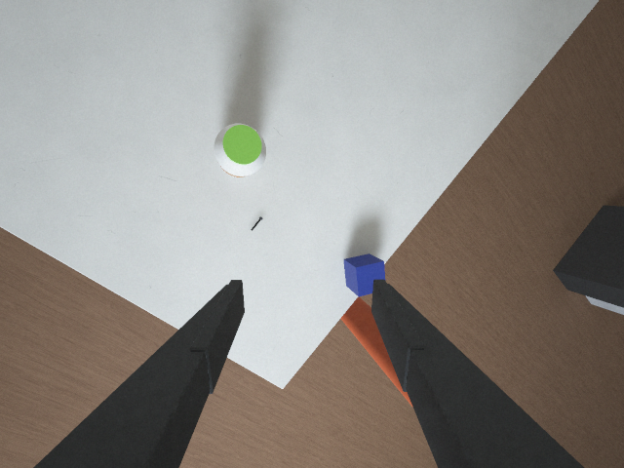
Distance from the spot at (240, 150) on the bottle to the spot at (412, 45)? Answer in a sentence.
Between the spot at (240, 150) on the bottle and the spot at (412, 45), the distance is 31.5 centimetres.

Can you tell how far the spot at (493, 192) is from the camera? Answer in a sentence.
The spot at (493, 192) sits 158.7 centimetres from the camera.

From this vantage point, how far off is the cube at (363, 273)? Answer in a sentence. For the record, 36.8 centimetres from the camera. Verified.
The z-distance from the camera to the cube at (363, 273) is 36.8 centimetres.

